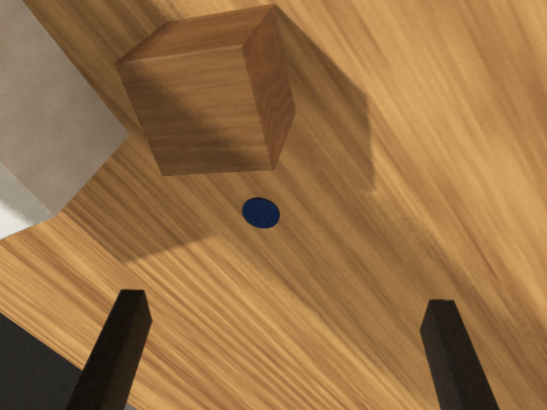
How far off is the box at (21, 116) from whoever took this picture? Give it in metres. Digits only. 0.188
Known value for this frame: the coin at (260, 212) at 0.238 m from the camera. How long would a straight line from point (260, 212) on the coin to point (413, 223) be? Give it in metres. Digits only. 0.079
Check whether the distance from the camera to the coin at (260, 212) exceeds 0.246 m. No.
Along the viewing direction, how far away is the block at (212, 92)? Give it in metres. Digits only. 0.147
